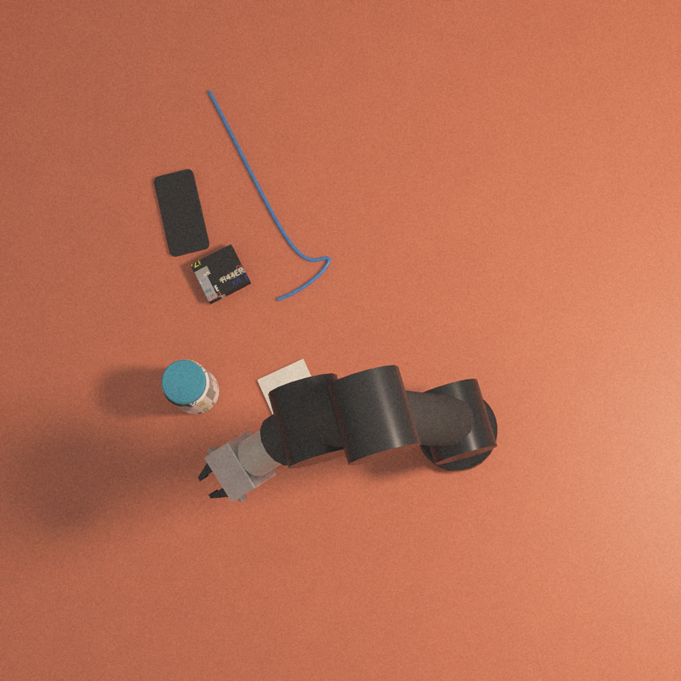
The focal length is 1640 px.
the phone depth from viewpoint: 2.8 m
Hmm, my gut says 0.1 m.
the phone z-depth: 2.8 m
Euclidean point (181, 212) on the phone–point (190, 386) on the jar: 0.3 m
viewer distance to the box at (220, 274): 2.7 m
